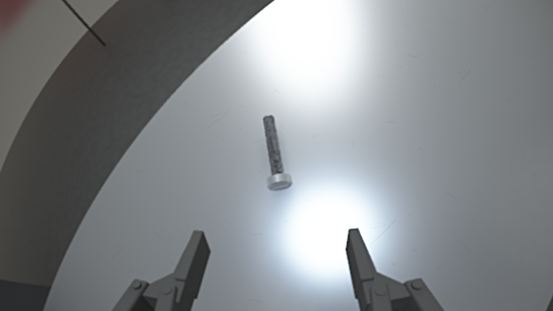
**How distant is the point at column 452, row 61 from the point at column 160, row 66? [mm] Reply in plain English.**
The straight-line distance between the point at column 160, row 66 and the point at column 452, row 61 is 1696 mm.

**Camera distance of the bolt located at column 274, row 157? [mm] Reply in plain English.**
In camera coordinates, the bolt located at column 274, row 157 has a depth of 220 mm.

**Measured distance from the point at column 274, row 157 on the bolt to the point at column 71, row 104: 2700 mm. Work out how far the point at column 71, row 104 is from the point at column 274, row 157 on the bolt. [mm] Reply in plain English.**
The direct distance between the point at column 274, row 157 on the bolt and the point at column 71, row 104 works out to 2700 mm.

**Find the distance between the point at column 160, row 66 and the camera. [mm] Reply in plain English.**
The depth of the point at column 160, row 66 is 1505 mm.

